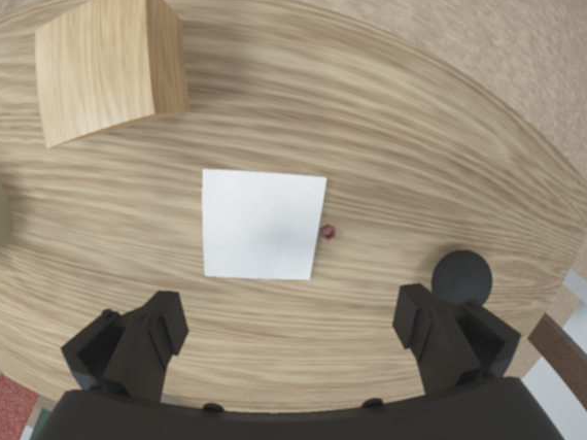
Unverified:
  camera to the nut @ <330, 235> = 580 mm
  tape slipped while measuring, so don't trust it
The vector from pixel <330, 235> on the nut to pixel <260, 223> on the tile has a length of 50 mm.
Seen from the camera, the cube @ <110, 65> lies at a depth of 77 mm.
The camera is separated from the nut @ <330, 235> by 188 mm.
